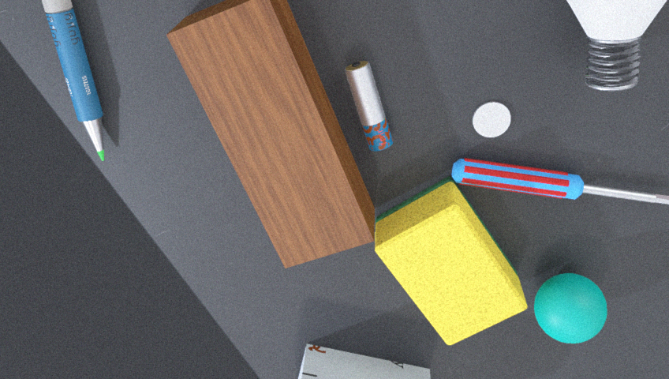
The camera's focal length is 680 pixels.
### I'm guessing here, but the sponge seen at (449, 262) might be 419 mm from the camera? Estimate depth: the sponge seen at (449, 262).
Roughly 393 mm from the viewpoint.

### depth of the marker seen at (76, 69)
Around 379 mm.

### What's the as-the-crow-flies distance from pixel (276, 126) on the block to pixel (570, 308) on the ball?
My estimate is 204 mm.

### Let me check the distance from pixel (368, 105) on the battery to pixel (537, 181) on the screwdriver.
Approximately 108 mm.

